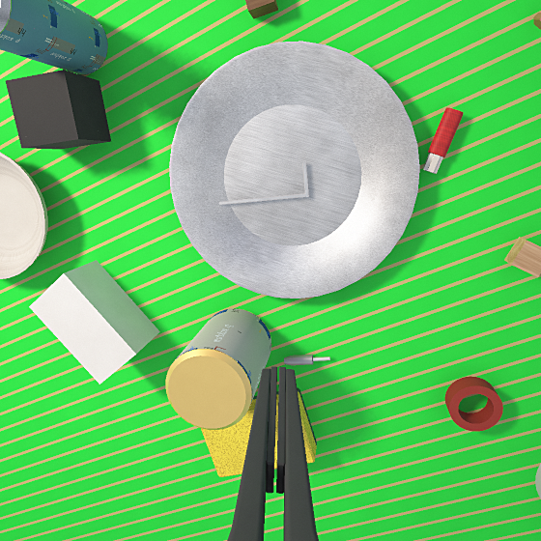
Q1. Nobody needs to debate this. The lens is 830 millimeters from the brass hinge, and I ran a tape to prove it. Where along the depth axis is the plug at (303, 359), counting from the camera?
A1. ~453 millimeters

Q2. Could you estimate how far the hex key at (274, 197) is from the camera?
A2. ~418 millimeters

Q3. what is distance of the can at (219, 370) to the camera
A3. ~359 millimeters

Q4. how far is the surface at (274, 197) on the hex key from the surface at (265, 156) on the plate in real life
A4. ~40 millimeters

